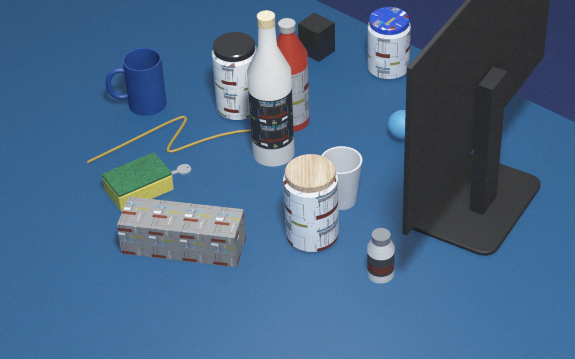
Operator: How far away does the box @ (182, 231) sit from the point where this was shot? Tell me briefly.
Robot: Its depth is about 2.28 m.
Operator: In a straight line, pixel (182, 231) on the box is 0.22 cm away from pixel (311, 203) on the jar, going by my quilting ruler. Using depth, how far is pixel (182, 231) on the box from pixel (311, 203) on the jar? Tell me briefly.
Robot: It looks closer to 0.22 m, so I'd double-check that 0.22 cm.
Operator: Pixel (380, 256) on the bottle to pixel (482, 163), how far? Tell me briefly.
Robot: roughly 0.24 m
